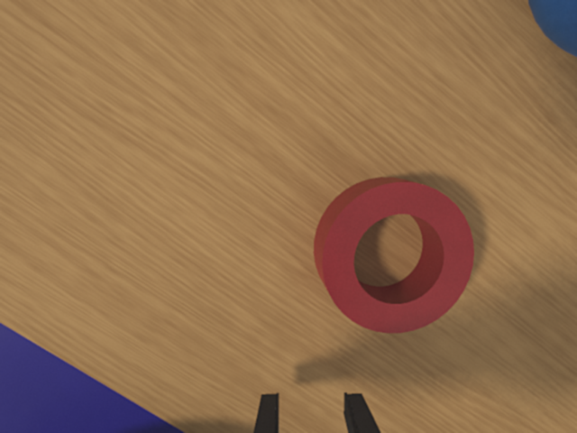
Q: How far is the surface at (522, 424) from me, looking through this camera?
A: 19.3 cm
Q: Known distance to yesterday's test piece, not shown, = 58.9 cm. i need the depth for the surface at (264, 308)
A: 17.2 cm
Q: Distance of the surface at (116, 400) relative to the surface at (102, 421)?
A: 1.1 cm
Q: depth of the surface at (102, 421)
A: 17.3 cm
